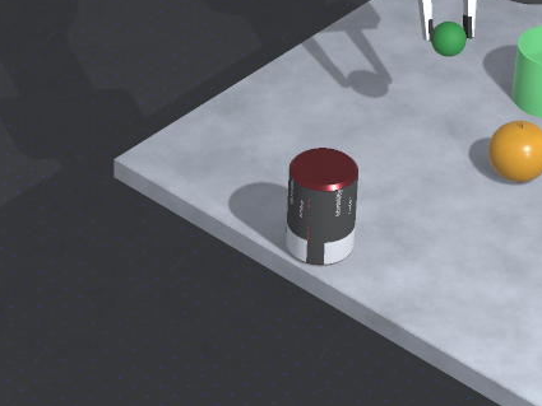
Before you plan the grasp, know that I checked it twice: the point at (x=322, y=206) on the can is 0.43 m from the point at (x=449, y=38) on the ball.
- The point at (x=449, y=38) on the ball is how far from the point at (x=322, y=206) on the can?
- 0.43 m
